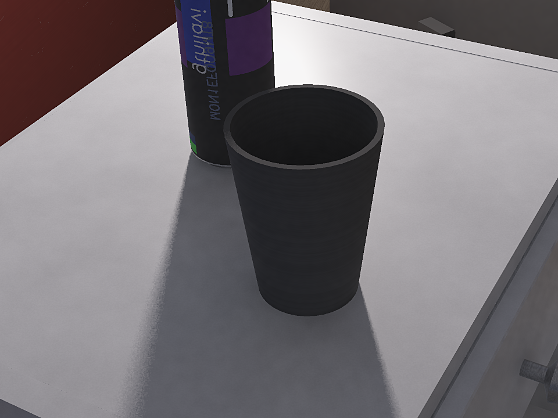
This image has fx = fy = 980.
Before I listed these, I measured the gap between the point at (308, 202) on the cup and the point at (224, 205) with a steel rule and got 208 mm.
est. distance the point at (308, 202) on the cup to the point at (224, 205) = 208 mm
